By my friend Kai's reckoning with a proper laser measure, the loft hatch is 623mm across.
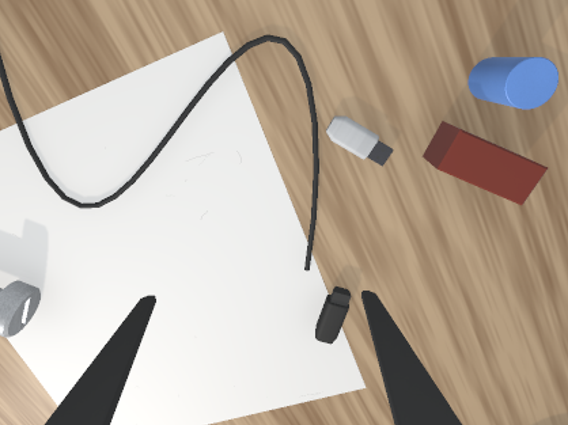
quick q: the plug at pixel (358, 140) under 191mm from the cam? nope
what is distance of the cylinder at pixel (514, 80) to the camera 177mm
